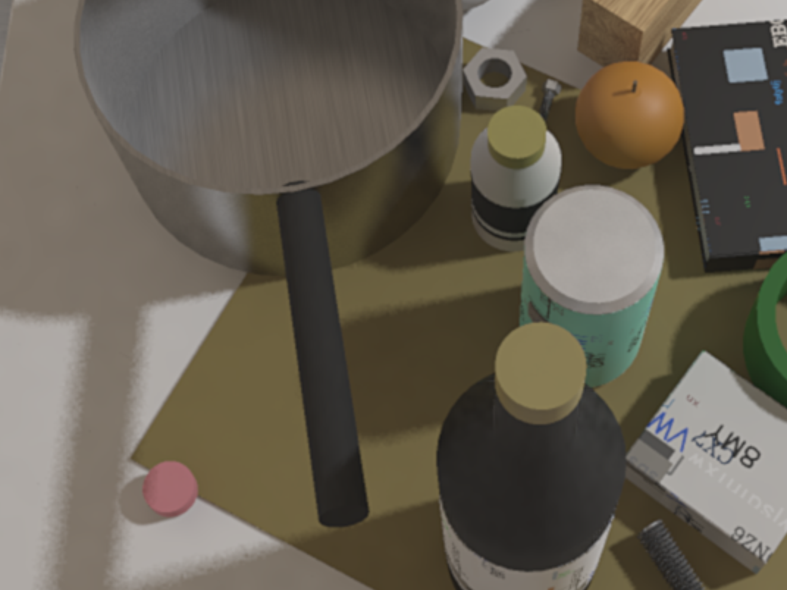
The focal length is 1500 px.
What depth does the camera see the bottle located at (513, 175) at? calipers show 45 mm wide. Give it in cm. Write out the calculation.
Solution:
Real span ~ 4.5 cm (from the question)
Edge pixels: (472, 178), (558, 178)
Apparent span = 558 - 472 = 86 px
Distance = focal length * real span / apparent span = 1500 * 4.5 / 86 = 78.5 cm
